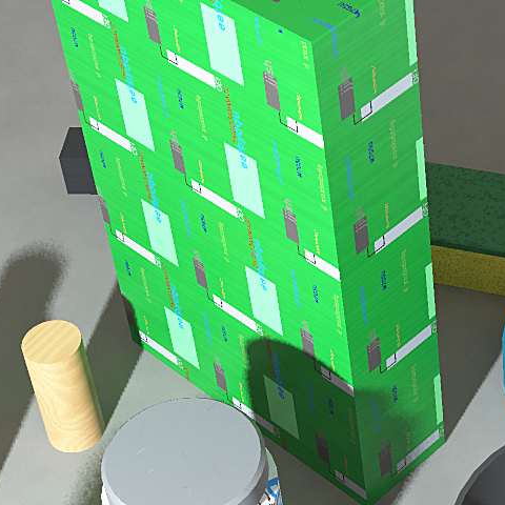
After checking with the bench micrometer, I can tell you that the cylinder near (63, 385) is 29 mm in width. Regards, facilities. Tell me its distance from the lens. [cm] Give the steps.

Actual size = 2.9 cm (given)
Edges: (36, 394), (91, 378)
Size in pixels = √((91 - 36)² + (394 - 378)²) = 57 px
Focal length ≈ 1800 px
Distance from the camera = focal length · actual size / size in pixels = 1800 · 2.9 / 57 = 91.6 cm
